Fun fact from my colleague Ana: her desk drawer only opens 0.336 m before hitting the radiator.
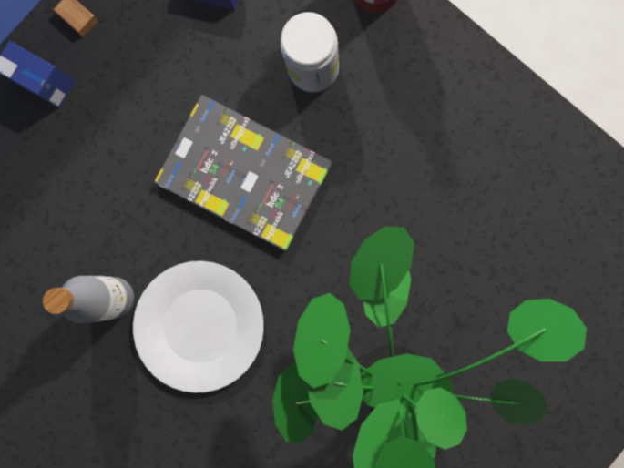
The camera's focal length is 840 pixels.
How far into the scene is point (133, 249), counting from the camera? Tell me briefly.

1.228 m from the camera.

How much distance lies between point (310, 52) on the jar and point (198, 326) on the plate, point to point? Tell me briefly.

About 0.419 m apart.

